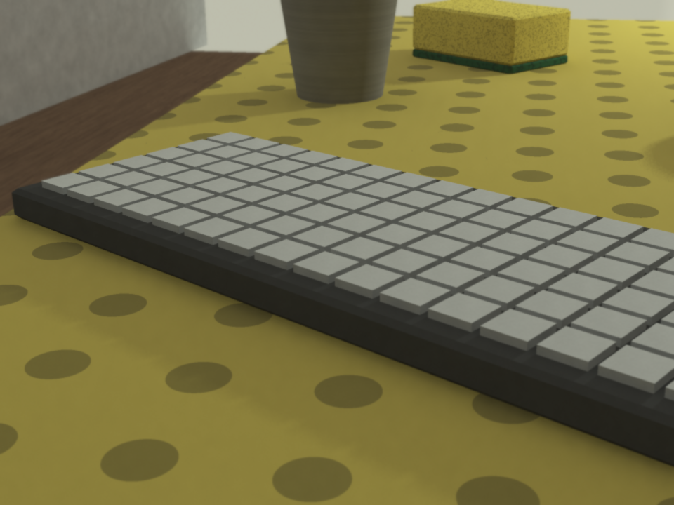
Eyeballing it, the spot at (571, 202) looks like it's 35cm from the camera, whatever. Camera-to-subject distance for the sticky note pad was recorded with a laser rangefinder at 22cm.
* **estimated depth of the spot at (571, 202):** 45cm.
